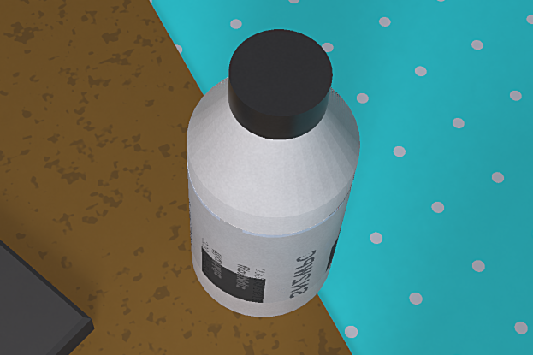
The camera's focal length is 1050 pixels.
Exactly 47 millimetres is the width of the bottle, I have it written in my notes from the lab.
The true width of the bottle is 47 millimetres.
